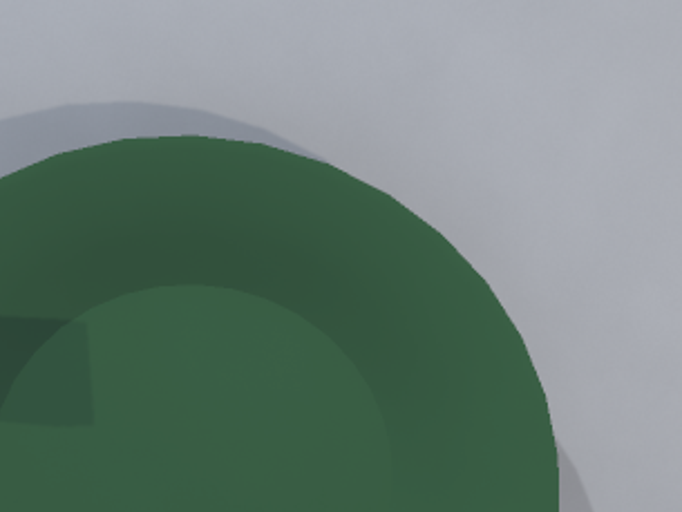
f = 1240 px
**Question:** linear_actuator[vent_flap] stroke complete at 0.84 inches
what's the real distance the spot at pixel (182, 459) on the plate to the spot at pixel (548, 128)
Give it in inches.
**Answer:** 4.7 inches

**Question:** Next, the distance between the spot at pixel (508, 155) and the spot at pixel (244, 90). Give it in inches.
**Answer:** 2.5 inches

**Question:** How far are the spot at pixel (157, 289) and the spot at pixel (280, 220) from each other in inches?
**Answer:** 1.4 inches

